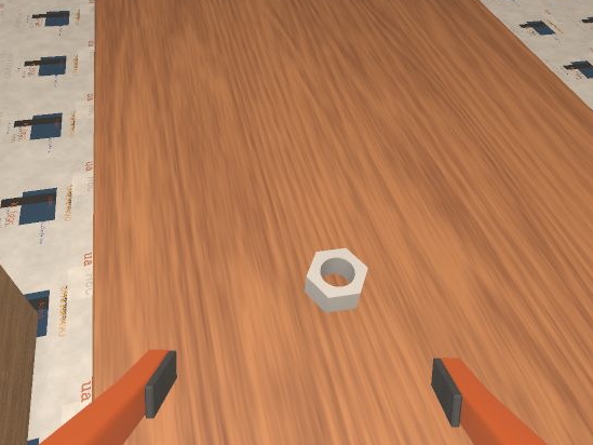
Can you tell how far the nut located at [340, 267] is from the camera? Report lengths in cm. 34 centimetres
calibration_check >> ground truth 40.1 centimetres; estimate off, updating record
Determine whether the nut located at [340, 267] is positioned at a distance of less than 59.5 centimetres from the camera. yes
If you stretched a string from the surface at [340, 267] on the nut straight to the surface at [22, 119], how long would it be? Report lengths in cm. 200.4 centimetres
